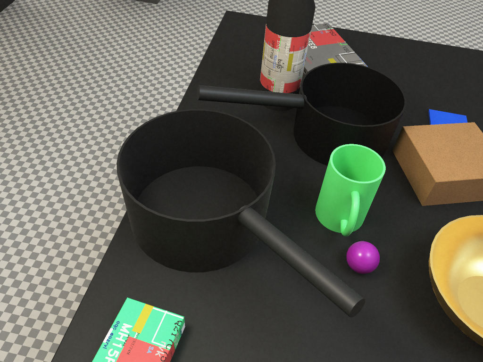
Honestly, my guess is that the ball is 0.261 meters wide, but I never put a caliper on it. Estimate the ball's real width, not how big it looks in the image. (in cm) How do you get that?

Depth ≈ 57.1 cm
Endpoints: (351, 268), (374, 246)
Span in pixels = √((374 − 351)² + (268 − 246)²) = 32 px
Focal length ≈ 440 px
Actual span = depth × span in pixels / focal length = 57.1 × 32 / 440 = 4.2 cm
